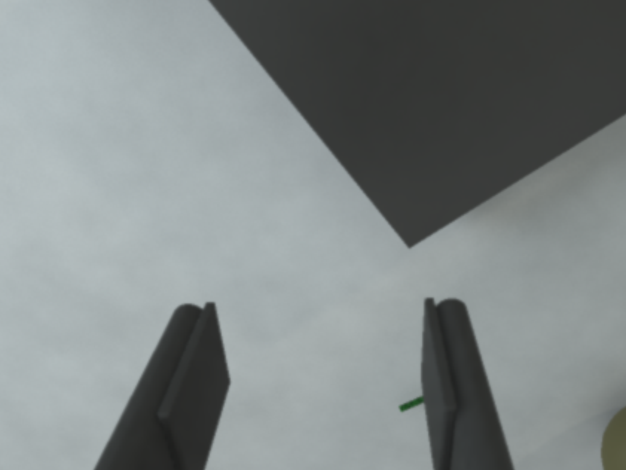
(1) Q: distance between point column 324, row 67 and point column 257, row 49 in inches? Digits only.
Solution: 0.8
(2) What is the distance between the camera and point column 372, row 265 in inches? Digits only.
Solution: 9.4
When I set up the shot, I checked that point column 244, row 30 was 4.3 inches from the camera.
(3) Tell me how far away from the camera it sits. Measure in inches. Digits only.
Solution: 4.3
